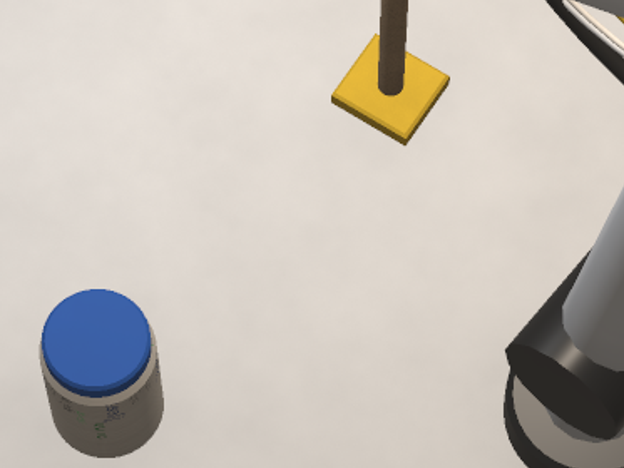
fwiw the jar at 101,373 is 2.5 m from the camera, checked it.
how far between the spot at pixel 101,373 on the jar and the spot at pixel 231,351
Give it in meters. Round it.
approximately 0.2 m
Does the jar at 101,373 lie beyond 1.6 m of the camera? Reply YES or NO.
YES
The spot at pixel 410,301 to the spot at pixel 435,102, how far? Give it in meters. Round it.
approximately 0.2 m
